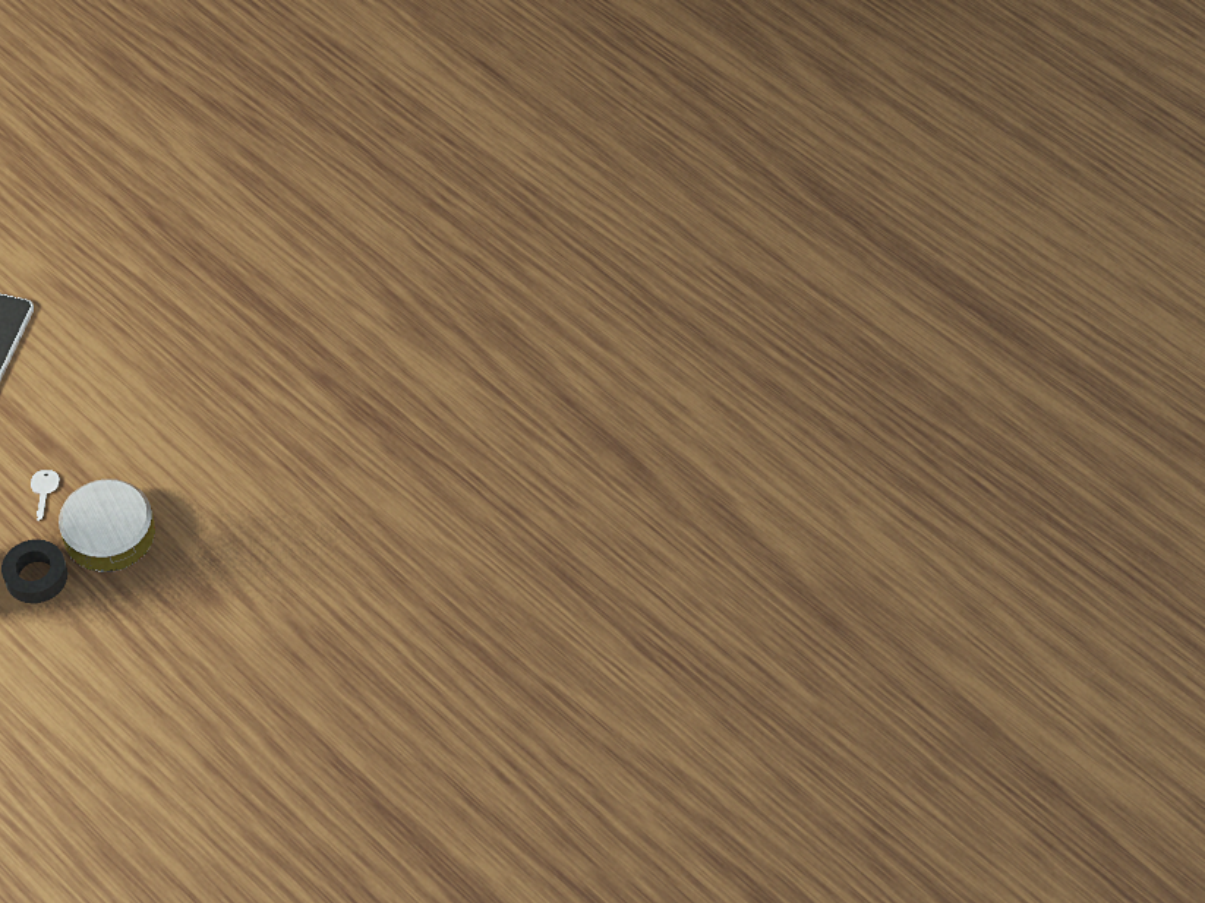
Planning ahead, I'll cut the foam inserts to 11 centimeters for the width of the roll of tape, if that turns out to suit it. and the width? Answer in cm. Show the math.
Distance from the camera ≈ 215.0 cm
Opposite edges: (2, 571), (66, 571)
Span in the image = 66 - 2 = 64 px
Focal length ≈ 2360 px
Physical span = distance from the camera * span in the image / focal length = 215.0 * 64 / 2360 = 5.8 cm
